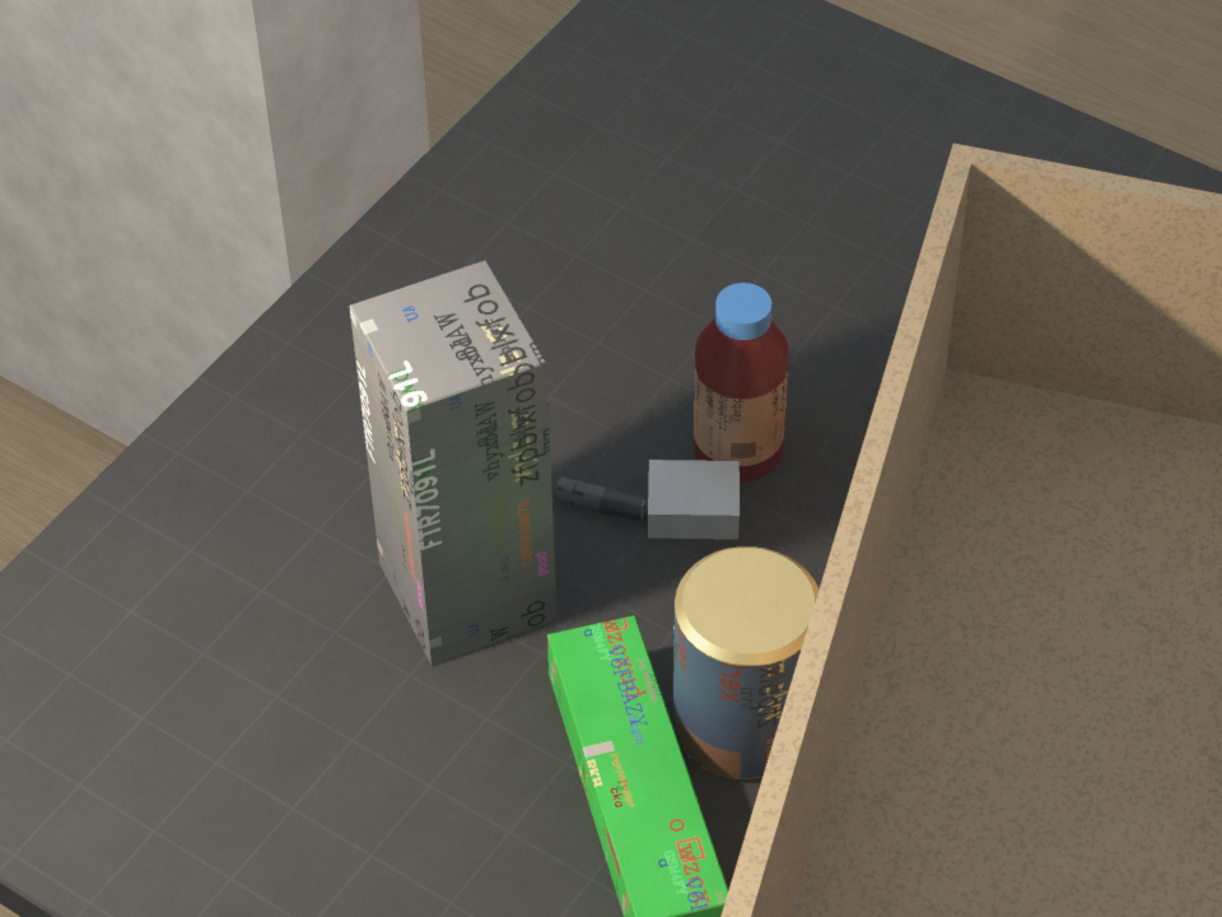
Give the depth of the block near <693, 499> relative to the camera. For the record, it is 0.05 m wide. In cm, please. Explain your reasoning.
Real size ≈ 5.0 cm (from the question)
Endpoints: (648, 498), (738, 500)
Size in the image = √((738 − 648)² + (500 − 498)²) = 90 px
Focal length ≈ 2850 px
Distance = focal length × real size ÷ size in the image = 2850 × 5.0 ÷ 90 = 158.3 cm
